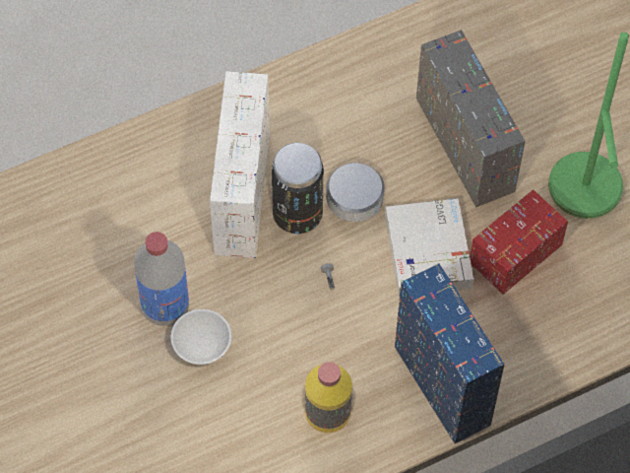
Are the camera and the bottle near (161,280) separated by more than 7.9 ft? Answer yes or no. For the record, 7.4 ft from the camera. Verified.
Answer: no
